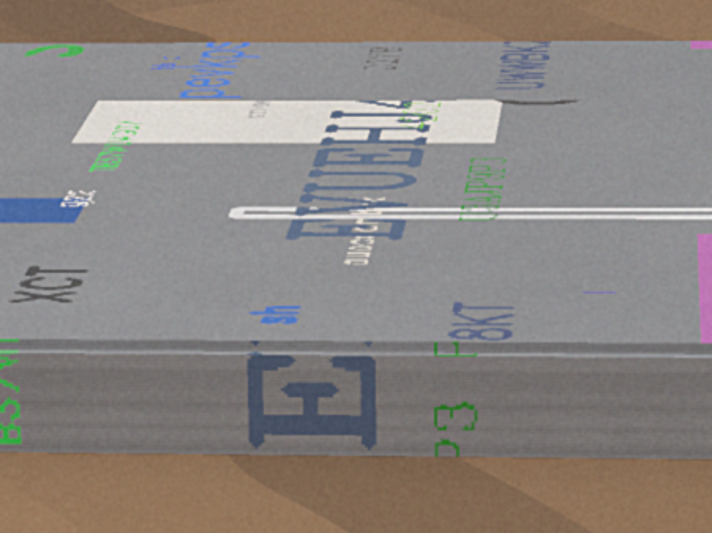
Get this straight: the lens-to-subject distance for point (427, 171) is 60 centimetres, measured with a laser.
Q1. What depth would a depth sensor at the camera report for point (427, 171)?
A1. 60 centimetres

